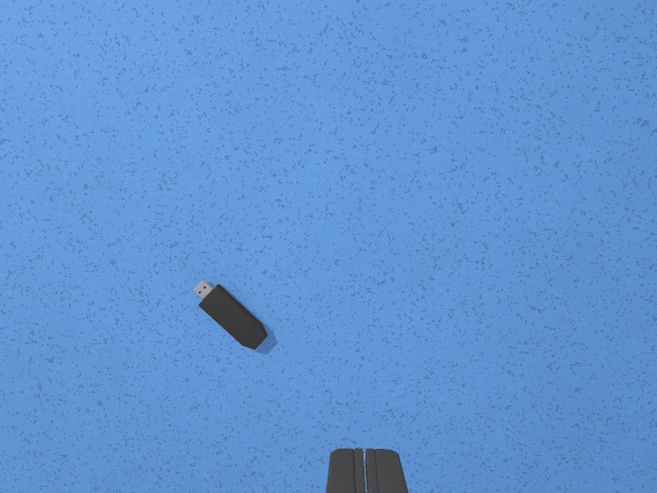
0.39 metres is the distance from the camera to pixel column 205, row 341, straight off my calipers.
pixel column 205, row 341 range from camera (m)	0.39
